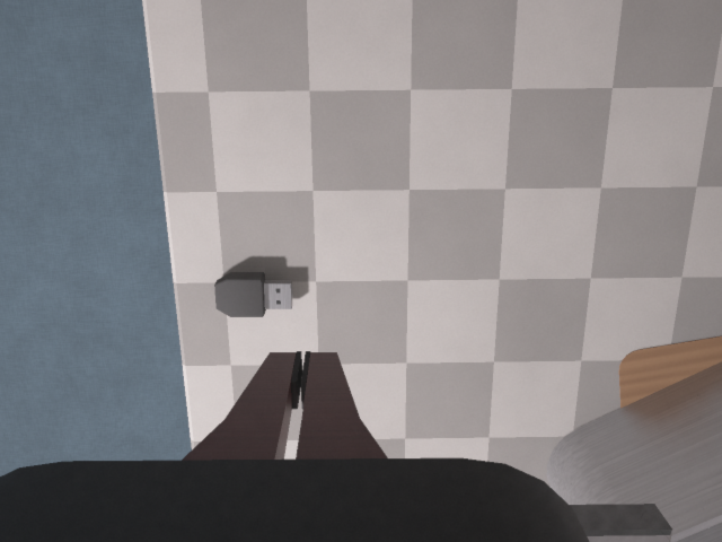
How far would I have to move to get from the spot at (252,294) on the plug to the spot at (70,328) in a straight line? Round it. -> roughly 91cm
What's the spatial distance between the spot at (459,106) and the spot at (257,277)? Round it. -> roughly 11cm
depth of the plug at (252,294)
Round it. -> roughly 27cm
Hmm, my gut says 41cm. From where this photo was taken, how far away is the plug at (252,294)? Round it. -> roughly 27cm
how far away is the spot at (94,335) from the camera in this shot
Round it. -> roughly 107cm
